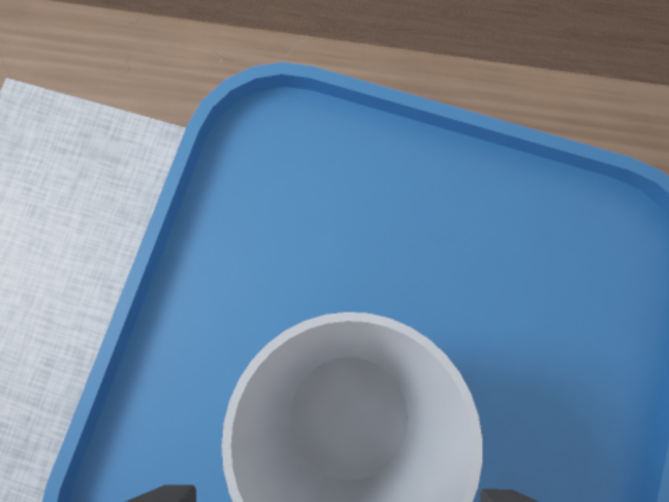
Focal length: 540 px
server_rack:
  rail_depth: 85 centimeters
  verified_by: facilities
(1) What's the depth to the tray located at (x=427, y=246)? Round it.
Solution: 27 centimeters
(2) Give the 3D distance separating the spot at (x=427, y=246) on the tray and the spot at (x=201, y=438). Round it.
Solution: 14 centimeters
